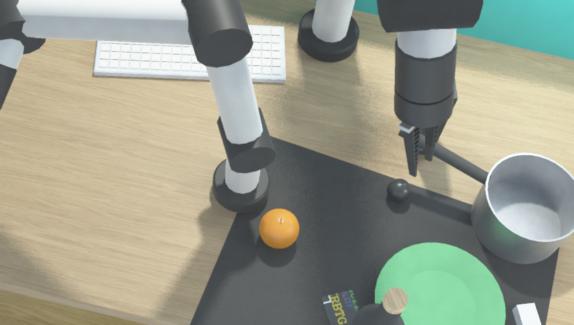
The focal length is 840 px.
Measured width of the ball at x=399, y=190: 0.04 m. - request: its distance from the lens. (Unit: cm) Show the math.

Real size: about 4.0 cm (your figure)
Edges: (387, 190), (410, 190)
Size in pixels = 410 - 387 = 23 px
Depth = focal length * real size / size in pixels = 840 * 4.0 / 23 = 146.1 cm
